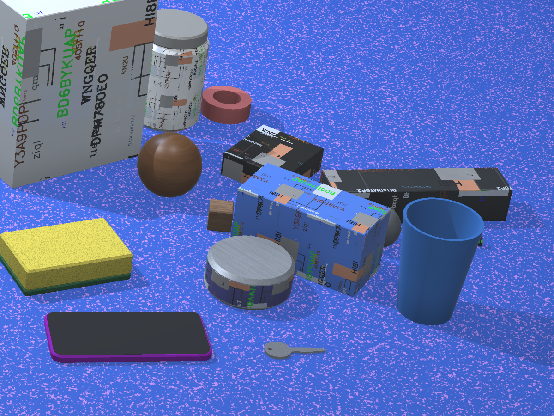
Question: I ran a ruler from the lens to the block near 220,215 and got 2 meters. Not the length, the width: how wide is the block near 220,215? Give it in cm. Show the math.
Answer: Depth ≈ 200.0 cm (your figure)
Endpoints: (208, 214), (232, 217)
Size in pixels = sqrt((232 - 208)^2 + (217 - 214)^2) = 24 px
Focal length ≈ 2000 px
Actual size = depth * size in pixels / focal length = 200.0 * 24 / 2000 = 2.4 cm
